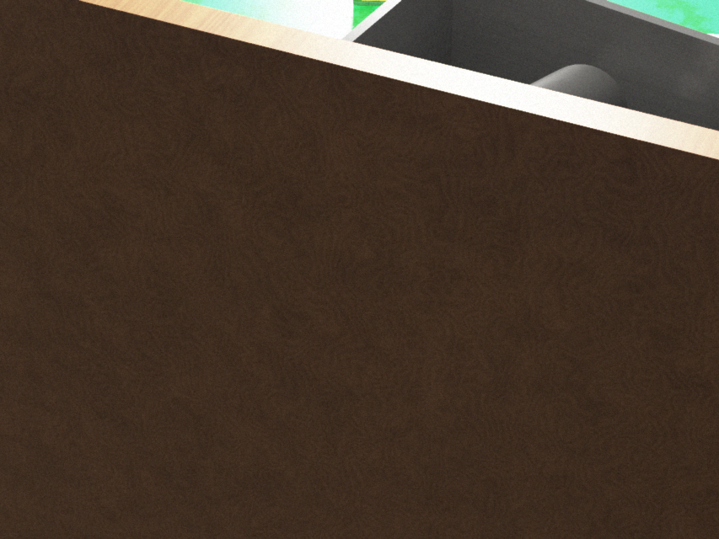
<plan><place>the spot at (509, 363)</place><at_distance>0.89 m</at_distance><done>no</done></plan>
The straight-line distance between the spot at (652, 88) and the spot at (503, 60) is 0.16 m.
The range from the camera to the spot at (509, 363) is 0.804 m.
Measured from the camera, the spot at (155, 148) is 0.812 m away.
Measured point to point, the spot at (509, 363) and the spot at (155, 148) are 0.229 m apart.
